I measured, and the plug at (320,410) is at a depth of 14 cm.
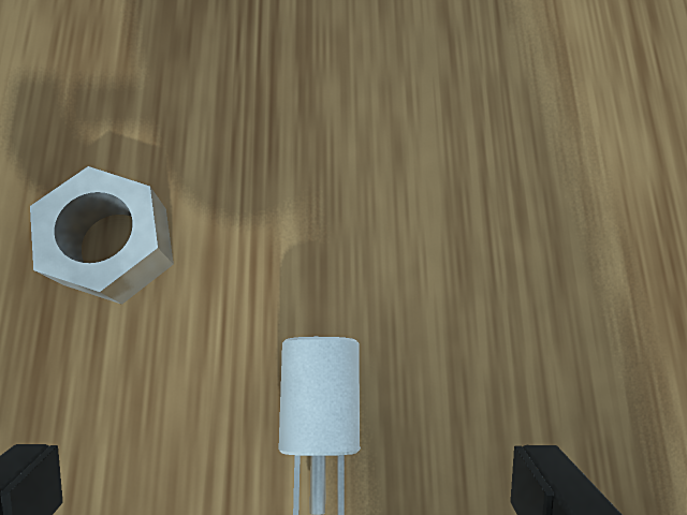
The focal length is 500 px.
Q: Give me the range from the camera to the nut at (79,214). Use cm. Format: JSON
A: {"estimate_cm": 17.5}
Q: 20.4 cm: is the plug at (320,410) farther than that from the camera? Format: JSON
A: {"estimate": false}
